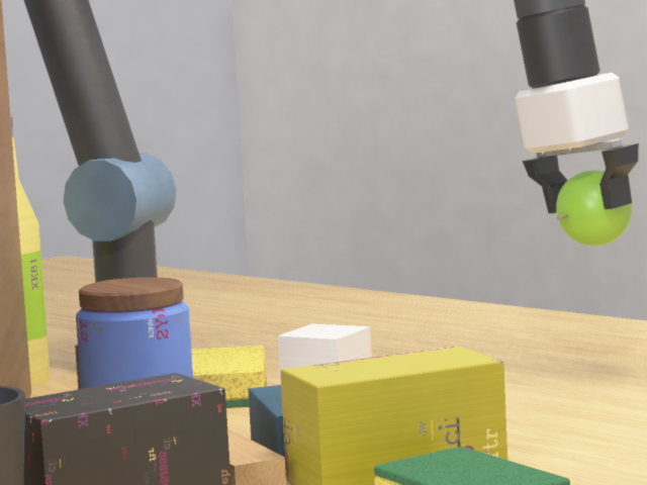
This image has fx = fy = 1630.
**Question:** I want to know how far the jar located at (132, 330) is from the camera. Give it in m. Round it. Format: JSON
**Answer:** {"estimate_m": 1.19}

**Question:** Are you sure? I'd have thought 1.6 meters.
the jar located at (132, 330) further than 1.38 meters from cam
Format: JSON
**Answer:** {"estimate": false}

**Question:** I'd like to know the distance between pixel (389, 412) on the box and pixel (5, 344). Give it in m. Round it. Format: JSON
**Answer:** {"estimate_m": 0.33}

